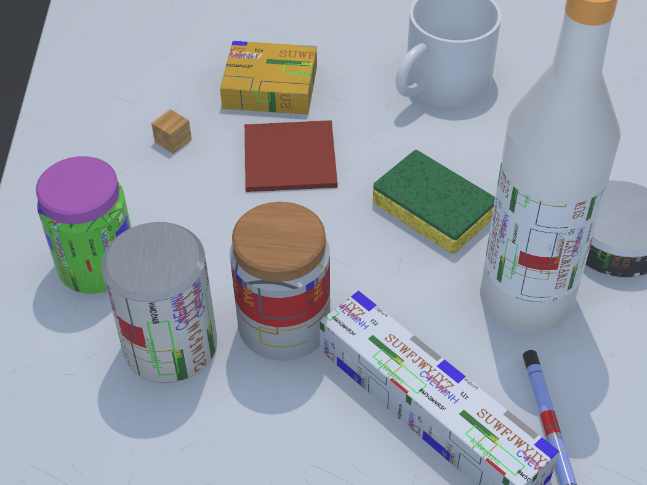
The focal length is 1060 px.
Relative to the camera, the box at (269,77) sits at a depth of 100.9 centimeters.
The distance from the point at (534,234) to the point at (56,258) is 37.6 centimeters.
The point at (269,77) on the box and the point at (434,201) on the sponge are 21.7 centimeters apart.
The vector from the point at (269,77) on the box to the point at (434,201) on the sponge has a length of 21.7 centimeters.
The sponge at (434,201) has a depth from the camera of 90.7 centimeters.
